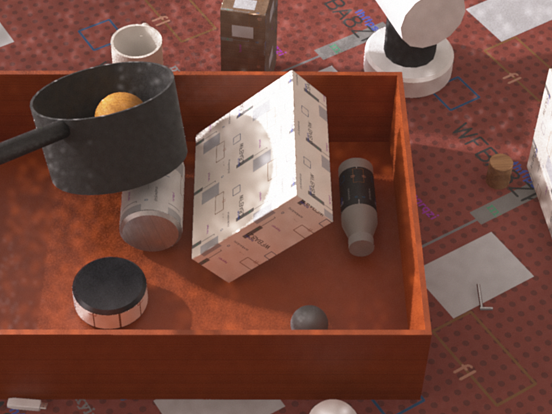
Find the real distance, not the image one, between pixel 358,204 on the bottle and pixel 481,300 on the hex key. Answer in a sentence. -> I get 0.18 m.
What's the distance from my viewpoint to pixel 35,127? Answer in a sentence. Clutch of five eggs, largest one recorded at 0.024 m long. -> I'd estimate 1.71 m.
